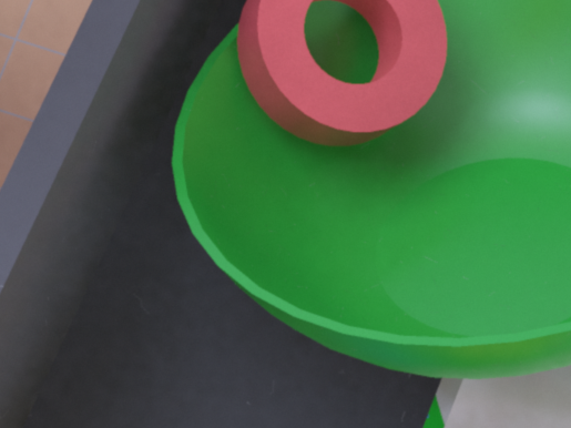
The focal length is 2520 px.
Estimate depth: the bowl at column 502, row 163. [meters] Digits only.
0.794
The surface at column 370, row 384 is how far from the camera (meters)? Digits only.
0.809
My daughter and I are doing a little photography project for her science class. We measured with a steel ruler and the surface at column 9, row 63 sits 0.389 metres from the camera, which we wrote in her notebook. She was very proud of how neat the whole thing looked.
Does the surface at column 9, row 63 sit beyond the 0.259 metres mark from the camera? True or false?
true
